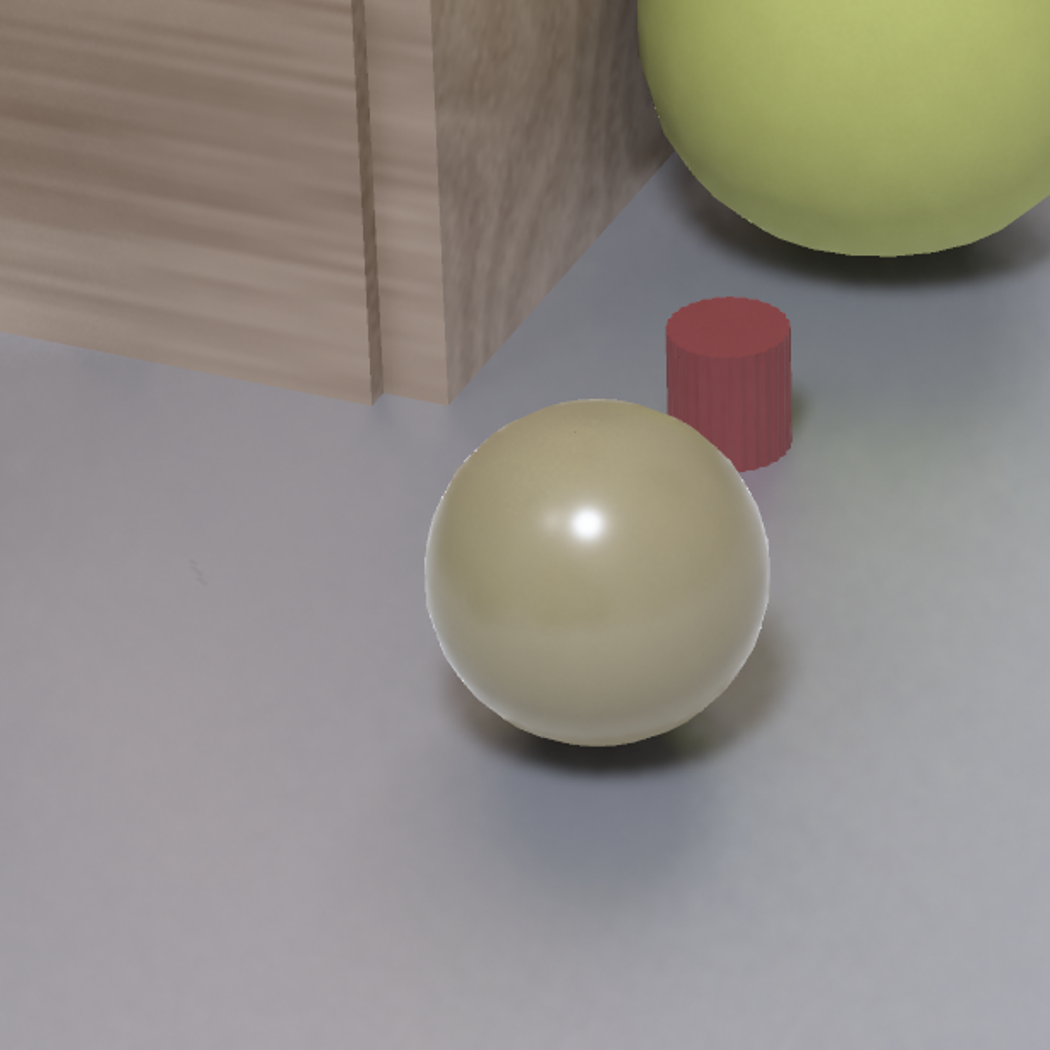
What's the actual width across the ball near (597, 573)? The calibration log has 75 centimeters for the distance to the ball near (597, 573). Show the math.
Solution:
Depth ≈ 75.0 cm (as stated)
Endpoints: (425, 572), (767, 572)
Span in pixels = 767 − 425 = 342 px
Focal length ≈ 6510 px
Real span = depth × span in pixels / focal length = 75.0 × 342 / 6510 = 3.9 cm
